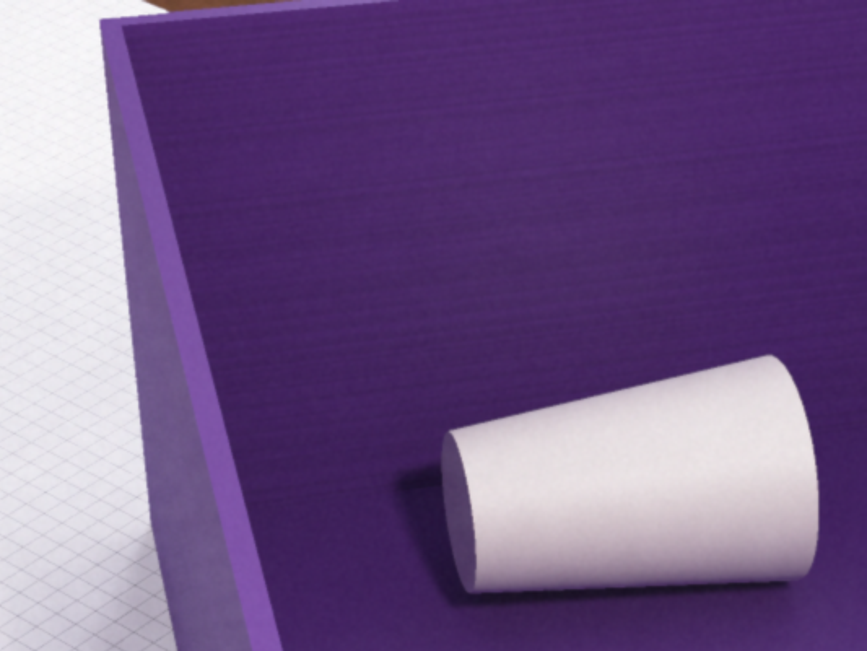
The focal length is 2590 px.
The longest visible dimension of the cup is 0.11 m.
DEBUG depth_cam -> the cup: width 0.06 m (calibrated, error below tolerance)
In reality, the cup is 0.06 m wide.
